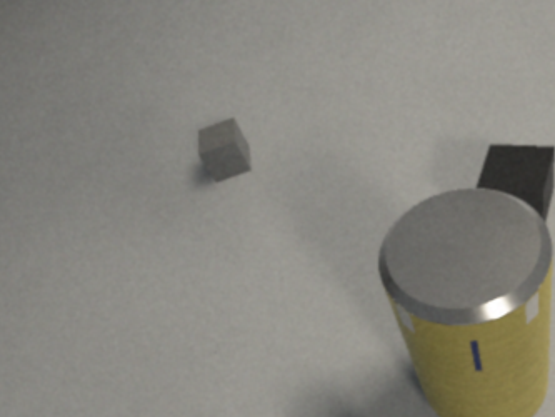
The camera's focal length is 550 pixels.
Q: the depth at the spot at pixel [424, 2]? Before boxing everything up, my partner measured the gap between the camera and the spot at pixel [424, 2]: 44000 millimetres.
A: About 565 millimetres, going by the photo. Is 44000 millimetres a typo?
